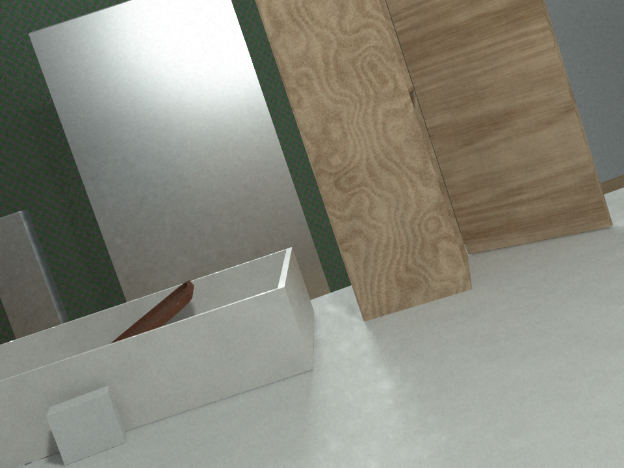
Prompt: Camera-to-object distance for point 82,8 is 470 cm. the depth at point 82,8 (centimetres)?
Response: The camera is separated from point 82,8 by 470 cm.

